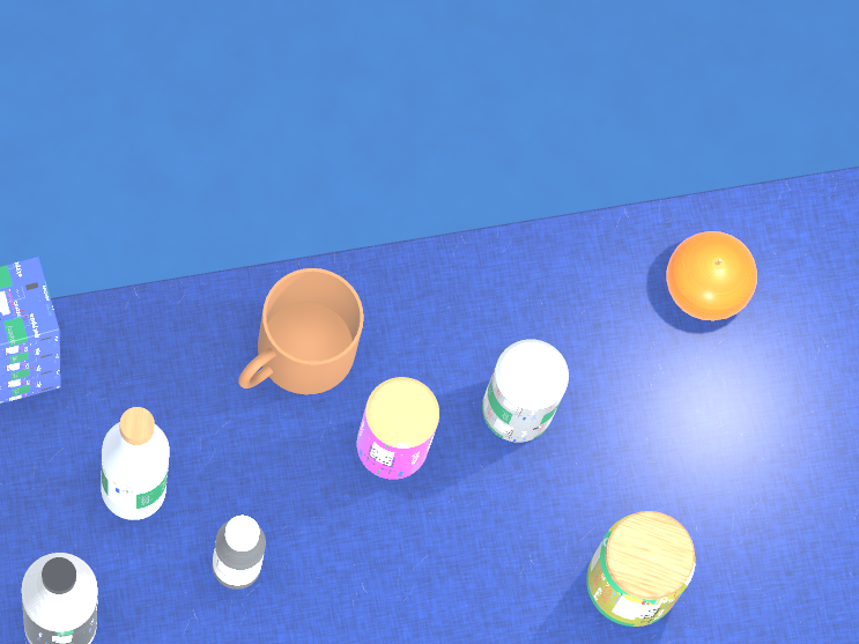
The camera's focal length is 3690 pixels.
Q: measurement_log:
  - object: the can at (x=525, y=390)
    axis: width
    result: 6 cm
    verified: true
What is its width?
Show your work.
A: True size ≈ 6.0 cm (as stated)
Answer: 6.0 cm
